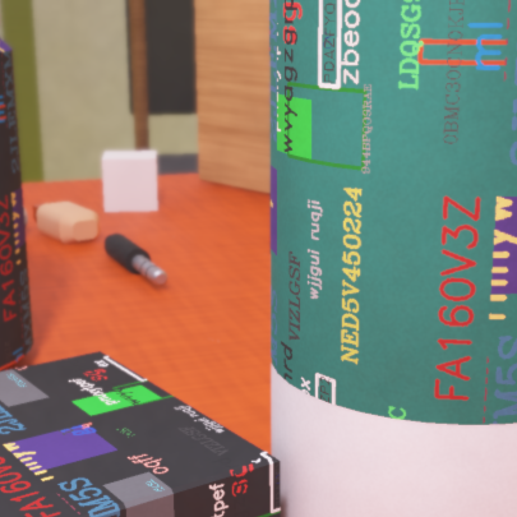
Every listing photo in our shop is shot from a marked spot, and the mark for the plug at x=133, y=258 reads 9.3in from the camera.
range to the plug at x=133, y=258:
9.3in.
